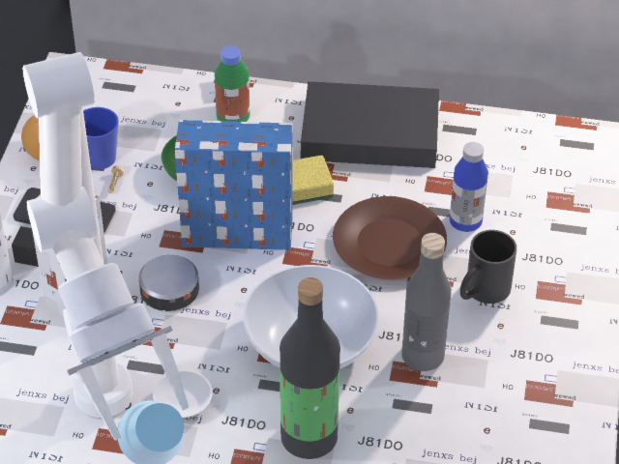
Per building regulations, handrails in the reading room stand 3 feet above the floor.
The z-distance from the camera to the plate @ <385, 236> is 8 feet.
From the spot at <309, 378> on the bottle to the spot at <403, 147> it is 2 feet.
